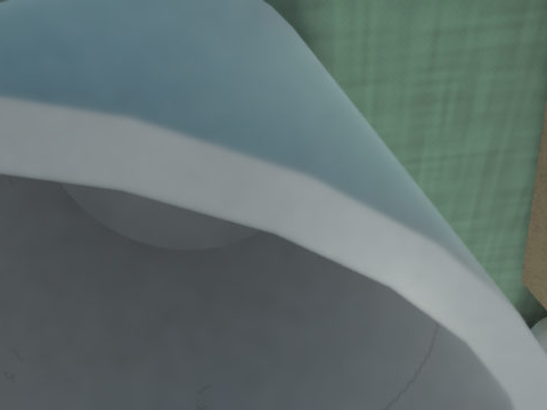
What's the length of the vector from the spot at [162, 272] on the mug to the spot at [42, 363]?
I get 1.7 inches.
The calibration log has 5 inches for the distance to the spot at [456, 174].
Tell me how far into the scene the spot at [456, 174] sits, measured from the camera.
5 inches.
